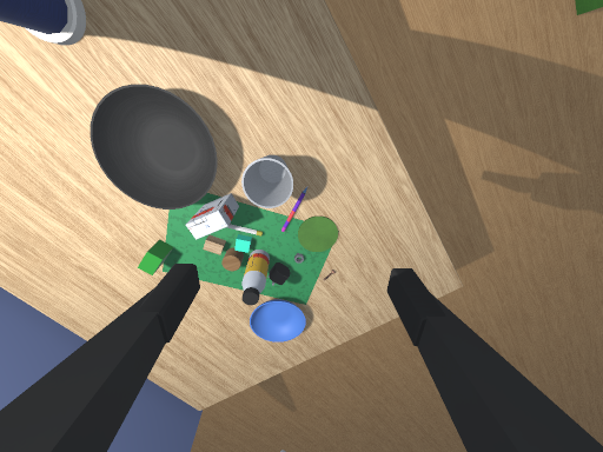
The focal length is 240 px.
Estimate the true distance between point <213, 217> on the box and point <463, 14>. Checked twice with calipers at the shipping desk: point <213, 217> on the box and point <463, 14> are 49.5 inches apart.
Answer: 49.5 inches
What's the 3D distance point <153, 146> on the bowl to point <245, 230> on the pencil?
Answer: 9.4 inches
